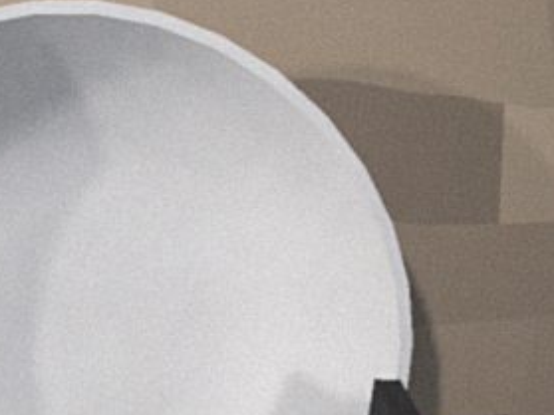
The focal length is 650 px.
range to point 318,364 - 166mm
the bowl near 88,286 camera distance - 170mm
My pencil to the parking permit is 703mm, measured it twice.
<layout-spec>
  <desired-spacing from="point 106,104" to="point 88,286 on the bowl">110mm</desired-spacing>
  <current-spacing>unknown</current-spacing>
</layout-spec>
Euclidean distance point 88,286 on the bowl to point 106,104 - 50mm
